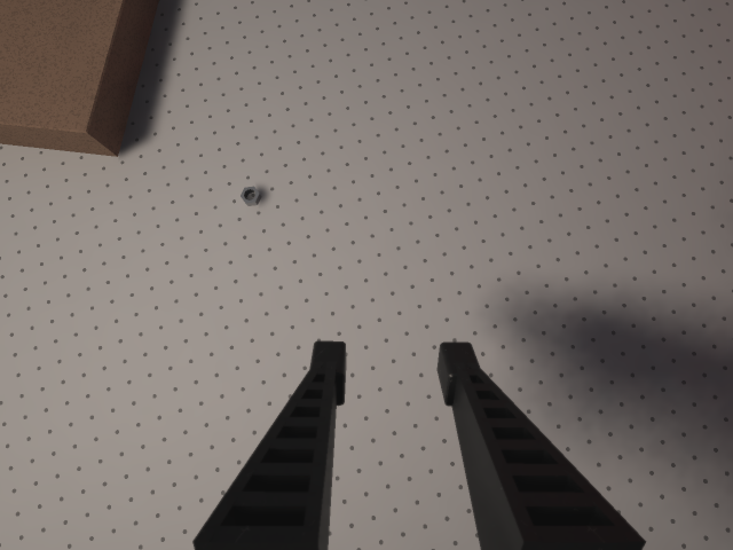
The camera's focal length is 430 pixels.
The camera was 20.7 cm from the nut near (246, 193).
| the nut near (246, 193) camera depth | 20.7 cm |
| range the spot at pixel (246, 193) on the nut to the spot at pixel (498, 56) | 14.5 cm |
